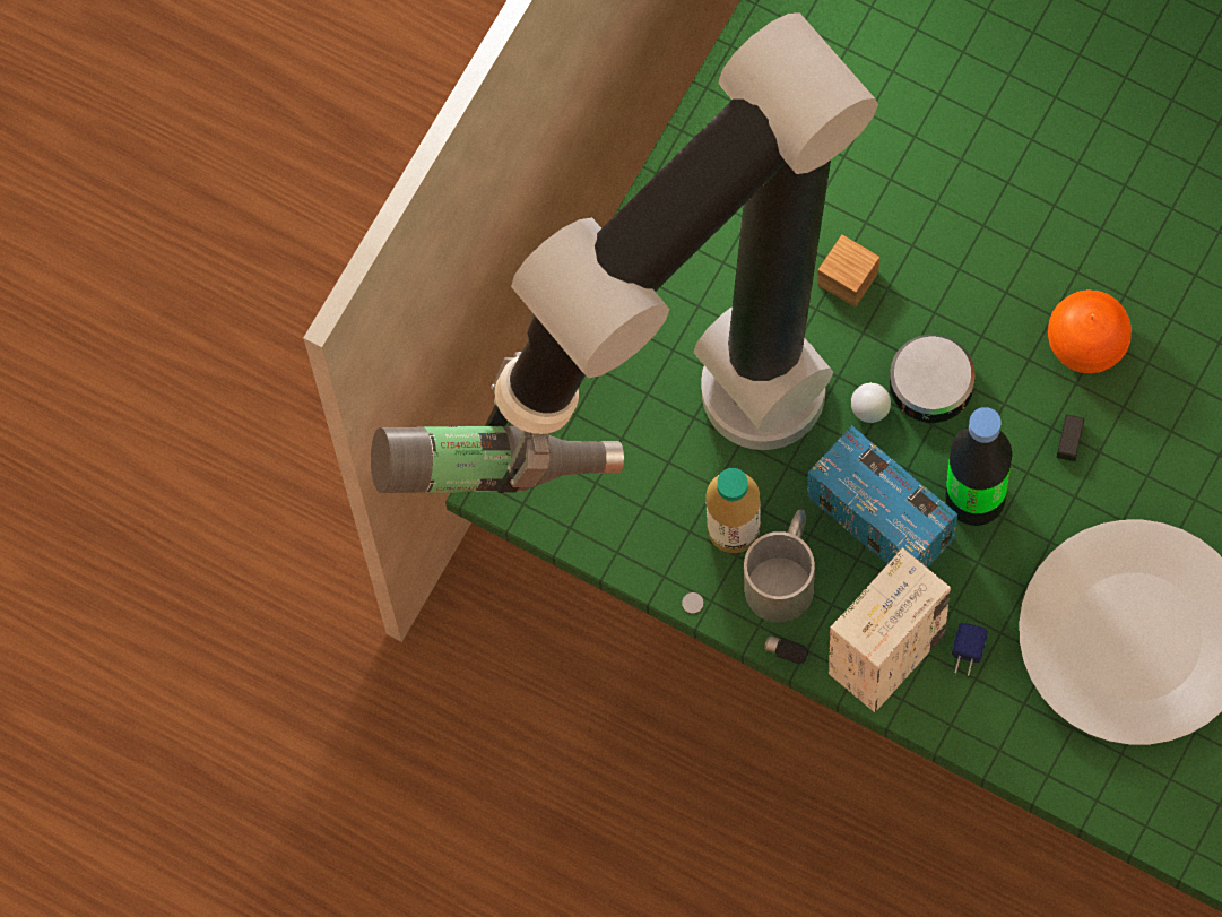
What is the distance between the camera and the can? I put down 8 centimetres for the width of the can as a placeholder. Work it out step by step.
Real span ~ 8.3 cm
Opposite edges: (890, 378), (973, 378)
Apparent span = 973 - 890 = 83 px
Focal length ~ 4720 px
Depth = focal length * real span / apparent span = 4720 * 8.3 / 83 = 472.0 cm
